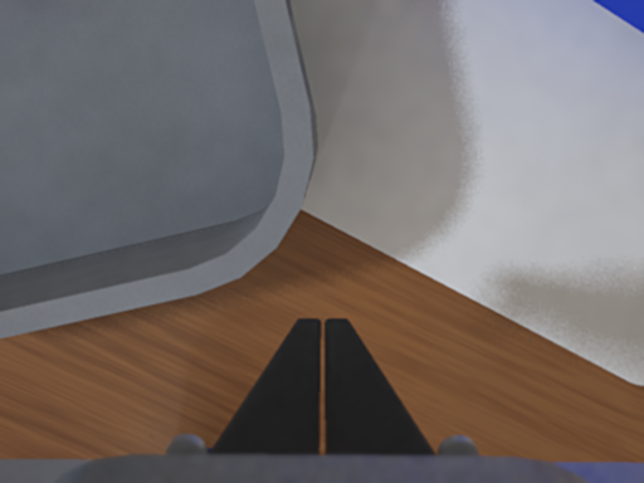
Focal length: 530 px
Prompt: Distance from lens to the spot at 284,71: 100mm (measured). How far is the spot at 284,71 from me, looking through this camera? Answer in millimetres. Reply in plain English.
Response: The spot at 284,71 sits 100mm from the camera.

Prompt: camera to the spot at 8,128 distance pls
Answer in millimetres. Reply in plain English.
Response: The depth at the spot at 8,128 is 161mm.

